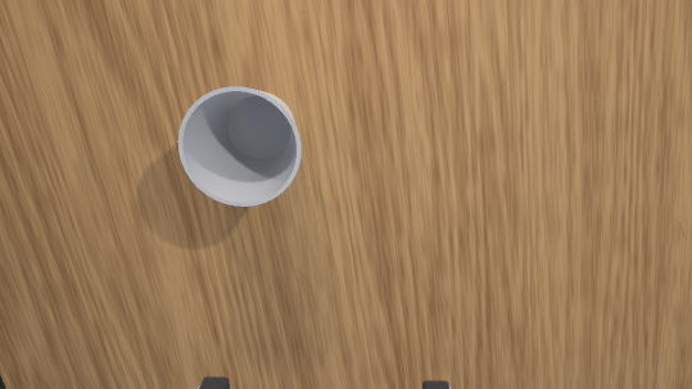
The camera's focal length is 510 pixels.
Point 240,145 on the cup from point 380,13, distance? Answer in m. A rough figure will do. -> Roughly 0.15 m in a straight line.
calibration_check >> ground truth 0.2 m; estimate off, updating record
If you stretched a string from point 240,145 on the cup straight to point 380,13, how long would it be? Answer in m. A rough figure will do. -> Straight line: 0.2 m.
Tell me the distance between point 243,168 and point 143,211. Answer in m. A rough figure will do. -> It comes to 0.14 m.
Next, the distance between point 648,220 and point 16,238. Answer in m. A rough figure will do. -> 0.72 m
